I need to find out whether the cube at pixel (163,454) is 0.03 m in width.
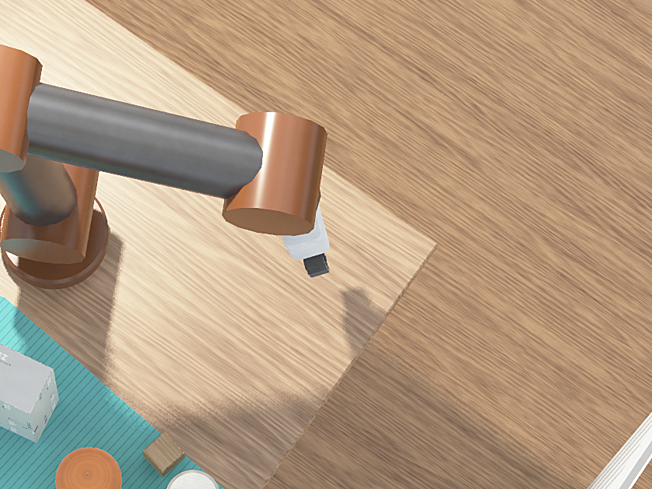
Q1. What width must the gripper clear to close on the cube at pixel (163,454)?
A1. 0.04 m.

